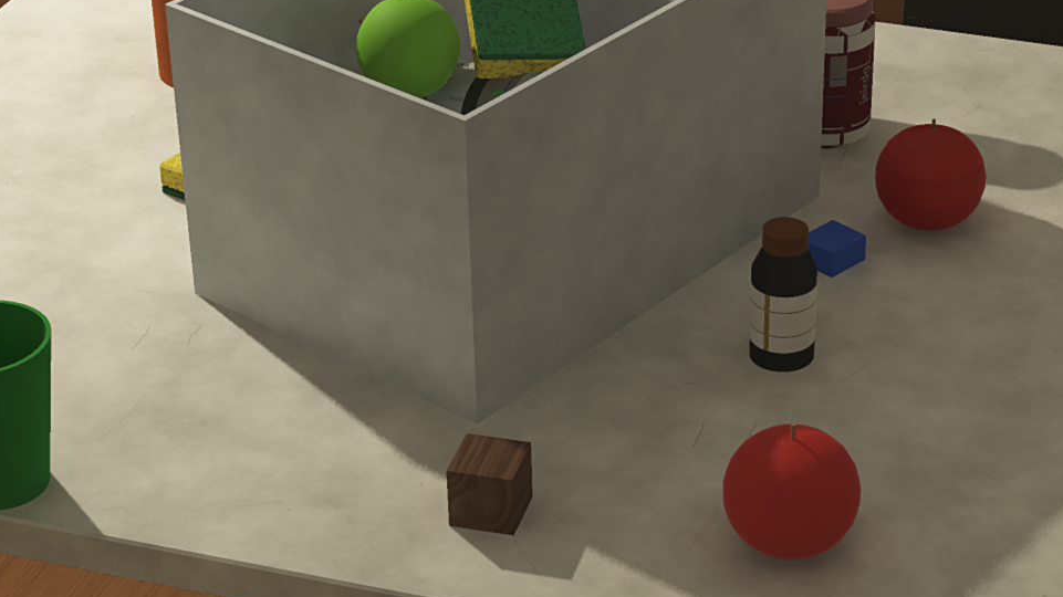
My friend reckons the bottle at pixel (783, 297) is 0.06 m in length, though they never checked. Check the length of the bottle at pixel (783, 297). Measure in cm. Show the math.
Depth ~ 178.0 cm
Opposite edges: (780, 372), (786, 217)
Span in pixels = sqrt((786 - 780)**2 + (372 - 217)**2) = 155 px
Focal length ~ 2710 px
Actual span = depth * span in pixels / focal length = 178.0 * 155 / 2710 = 10.2 cm
